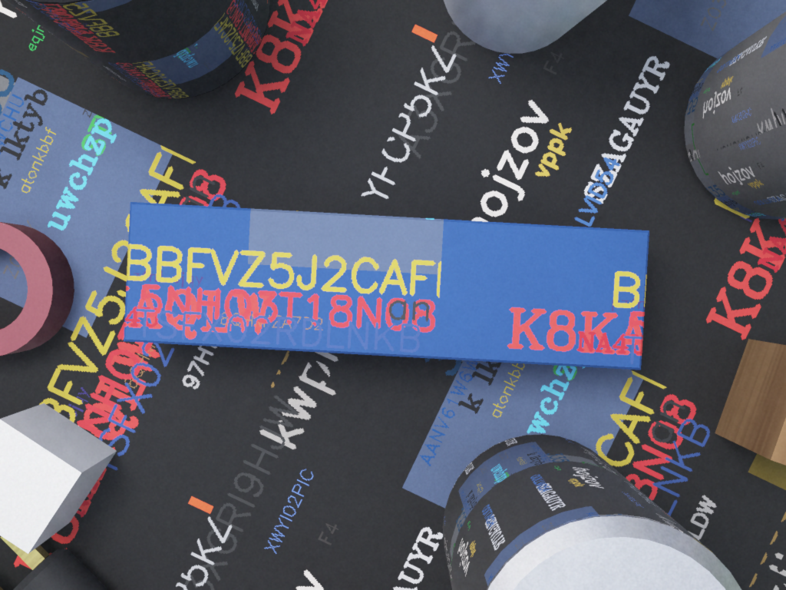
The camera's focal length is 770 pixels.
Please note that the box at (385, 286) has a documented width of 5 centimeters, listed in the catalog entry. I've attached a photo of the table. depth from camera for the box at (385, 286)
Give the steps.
True size = 5.0 cm (your figure)
Opposite edges: (382, 354), (389, 216)
Size in pixels = sqrt((389 - 382)^2 + (354 - 216)^2) = 138 px
Distance = focal length * true size / size in pixels = 770 * 5.0 / 138 = 27.9 cm
